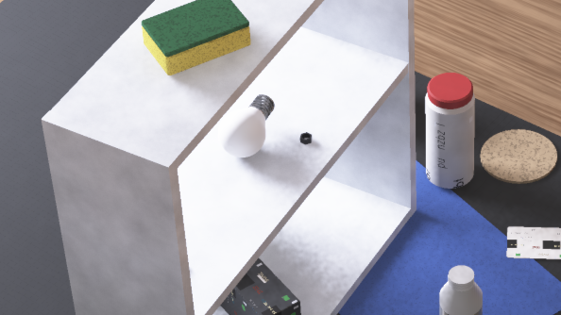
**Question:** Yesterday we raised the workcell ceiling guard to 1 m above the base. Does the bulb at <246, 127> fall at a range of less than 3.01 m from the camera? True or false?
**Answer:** True.

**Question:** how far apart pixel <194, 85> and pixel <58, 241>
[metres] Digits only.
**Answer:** 0.62

